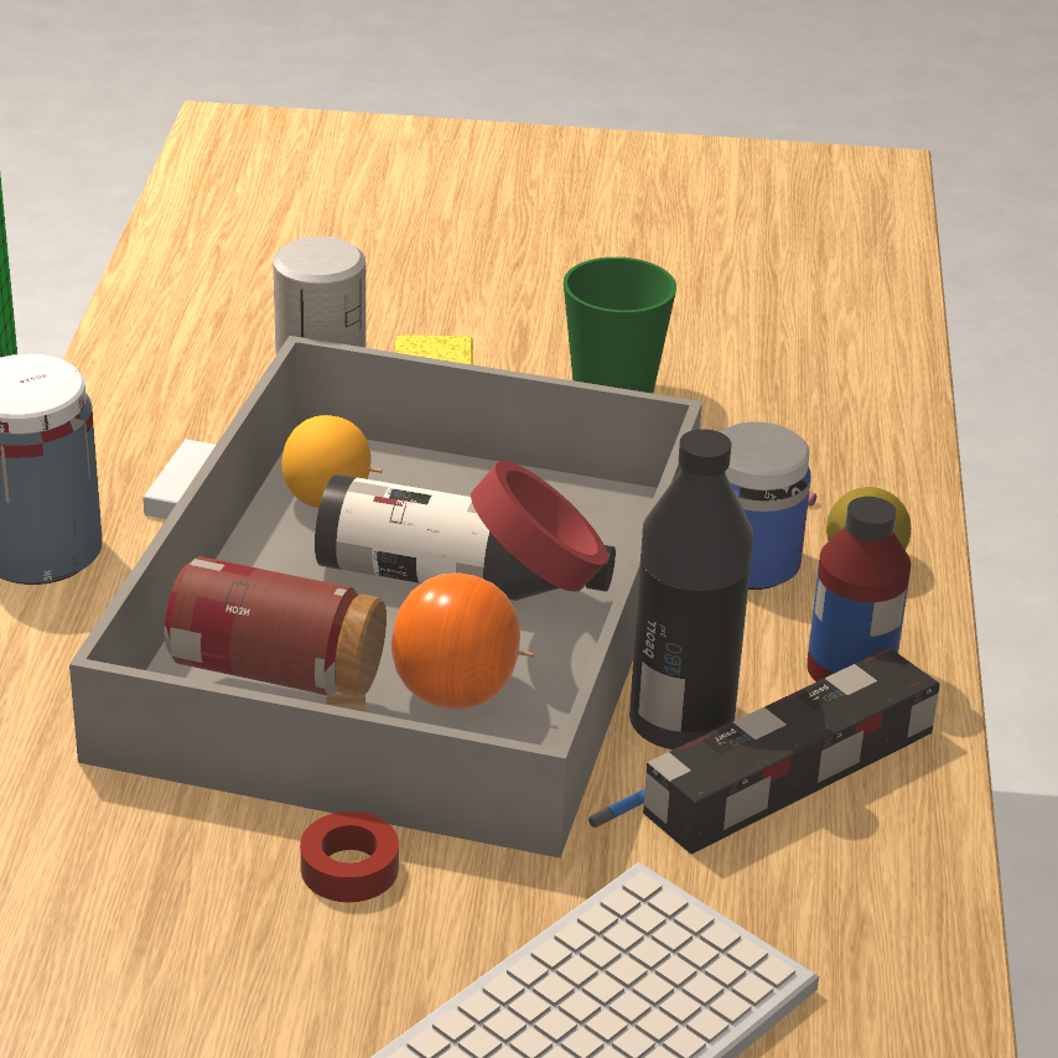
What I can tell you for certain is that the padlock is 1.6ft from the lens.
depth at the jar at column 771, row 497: 5.4ft
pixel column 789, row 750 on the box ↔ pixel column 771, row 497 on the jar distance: 0.7ft
